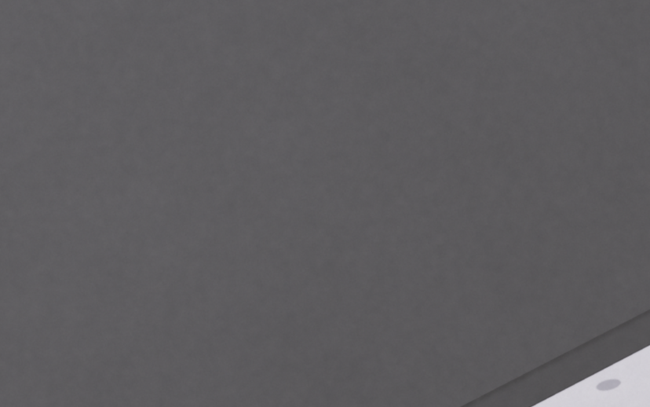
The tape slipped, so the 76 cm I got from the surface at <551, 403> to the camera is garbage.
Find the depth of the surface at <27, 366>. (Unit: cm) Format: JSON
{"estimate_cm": 86.2}
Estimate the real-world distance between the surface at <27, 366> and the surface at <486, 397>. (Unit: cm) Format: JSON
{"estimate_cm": 15.6}
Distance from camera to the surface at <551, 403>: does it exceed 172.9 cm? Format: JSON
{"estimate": false}
